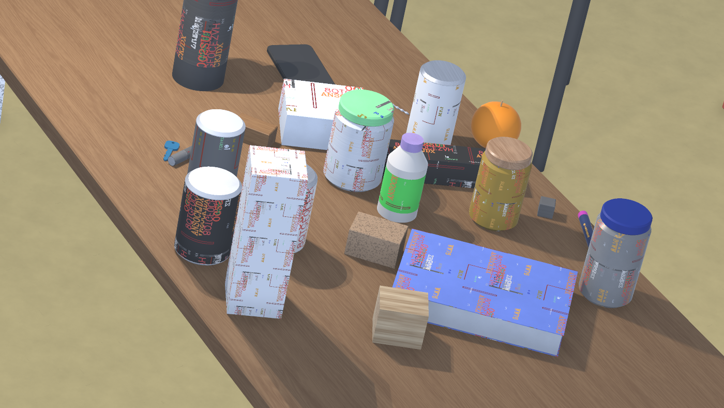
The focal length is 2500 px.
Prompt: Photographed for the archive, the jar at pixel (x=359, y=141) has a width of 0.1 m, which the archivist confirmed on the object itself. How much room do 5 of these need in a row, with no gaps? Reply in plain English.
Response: It works out to 0.5 m.

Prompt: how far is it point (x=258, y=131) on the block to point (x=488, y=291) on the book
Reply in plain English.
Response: I get 0.56 m.

